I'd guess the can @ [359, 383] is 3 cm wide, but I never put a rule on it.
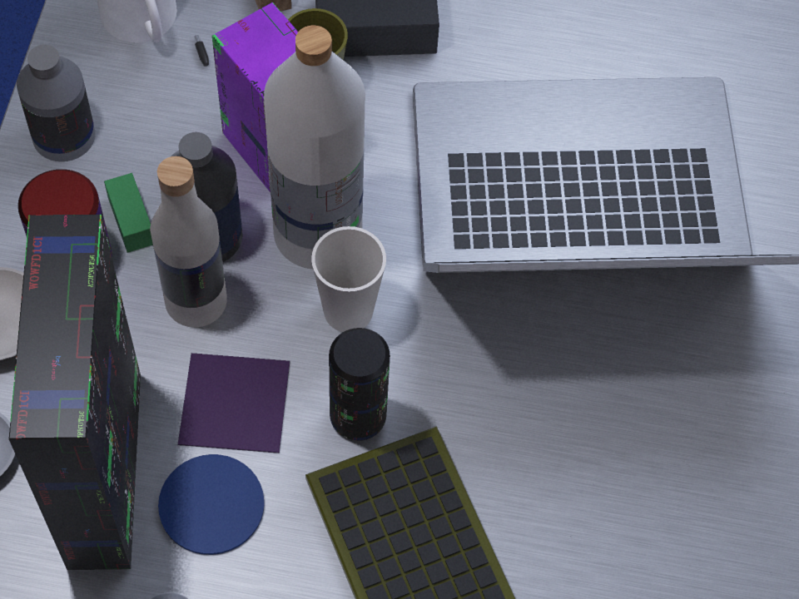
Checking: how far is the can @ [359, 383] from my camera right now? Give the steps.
True size ≈ 5.1 cm
Endpoints: (330, 384), (388, 384)
Size in the image = 388 - 330 = 58 px
Focal length ≈ 1660 px
Distance from the camera = focal length × true size / size in the image = 1660 × 5.1 / 58 = 146.0 cm
